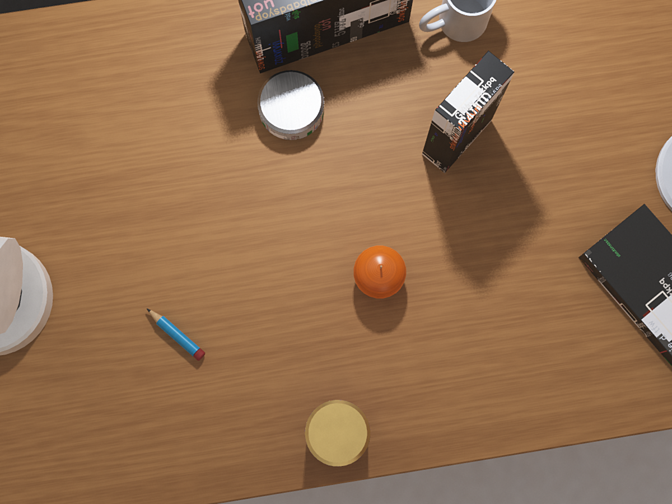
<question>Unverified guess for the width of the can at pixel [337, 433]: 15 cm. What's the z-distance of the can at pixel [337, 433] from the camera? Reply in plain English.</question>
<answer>The can at pixel [337, 433] is at a depth of 117.6 cm.</answer>
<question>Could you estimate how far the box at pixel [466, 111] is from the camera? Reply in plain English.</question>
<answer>The distance between the lens and the box at pixel [466, 111] is 117.6 cm.</answer>
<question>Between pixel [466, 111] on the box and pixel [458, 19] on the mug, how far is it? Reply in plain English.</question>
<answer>The 3D distance between pixel [458, 19] on the mug and pixel [466, 111] on the box comes to 19.6 cm.</answer>
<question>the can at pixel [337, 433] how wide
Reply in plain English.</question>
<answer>The width of the can at pixel [337, 433] is 7.3 cm.</answer>
